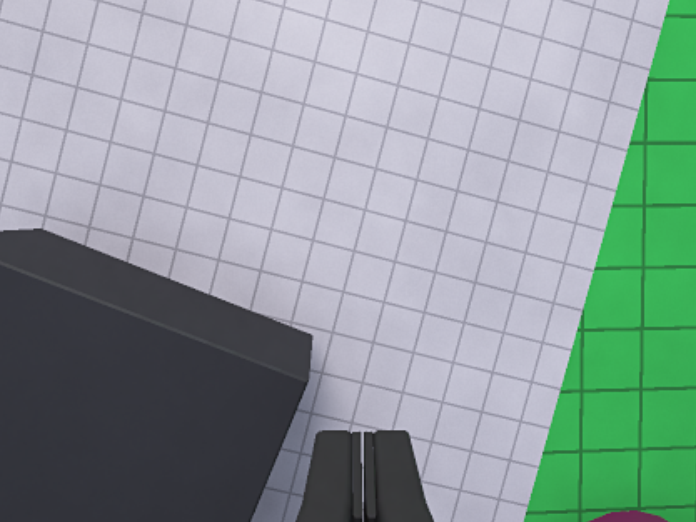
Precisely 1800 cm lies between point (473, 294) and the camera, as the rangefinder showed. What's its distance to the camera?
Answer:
1800 cm can't be right. It looks like about 24.7 cm.
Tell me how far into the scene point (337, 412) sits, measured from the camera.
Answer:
24.9 cm
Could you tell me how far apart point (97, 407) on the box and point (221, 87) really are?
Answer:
13.1 cm
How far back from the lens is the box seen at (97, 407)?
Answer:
17.6 cm
